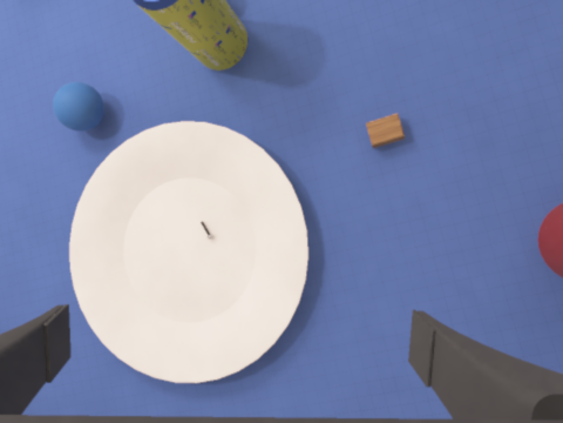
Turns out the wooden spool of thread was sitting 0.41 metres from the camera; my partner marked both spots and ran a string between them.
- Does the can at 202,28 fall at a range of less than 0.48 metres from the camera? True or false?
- true
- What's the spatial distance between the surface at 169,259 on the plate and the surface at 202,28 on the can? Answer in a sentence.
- I get 0.212 metres.
